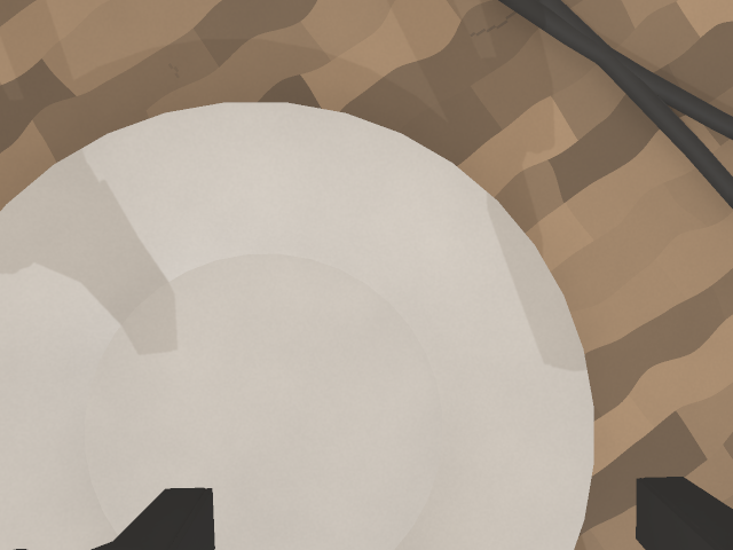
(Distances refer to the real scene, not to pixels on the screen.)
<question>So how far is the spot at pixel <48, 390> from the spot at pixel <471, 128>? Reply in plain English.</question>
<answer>About 12 centimeters.</answer>
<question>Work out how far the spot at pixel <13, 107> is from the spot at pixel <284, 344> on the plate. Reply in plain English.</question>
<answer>Roughly 8.7 centimeters in a straight line.</answer>
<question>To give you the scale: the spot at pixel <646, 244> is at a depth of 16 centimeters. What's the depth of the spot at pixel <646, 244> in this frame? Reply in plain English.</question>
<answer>The camera is 16 centimeters from the spot at pixel <646, 244>.</answer>
